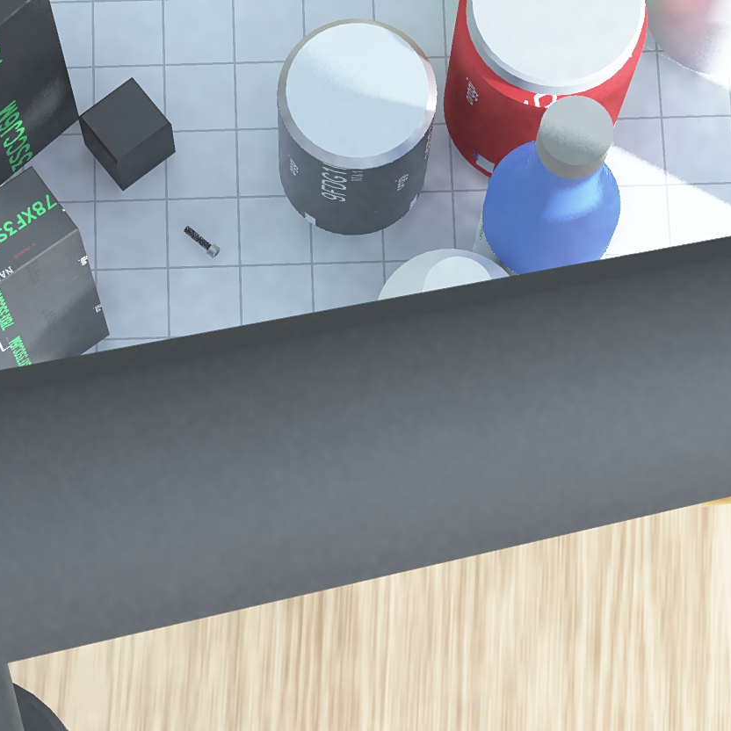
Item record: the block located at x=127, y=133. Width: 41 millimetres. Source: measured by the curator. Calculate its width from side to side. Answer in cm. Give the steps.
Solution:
Real span = 4.1 cm (as stated)
Answer: 4.1 cm
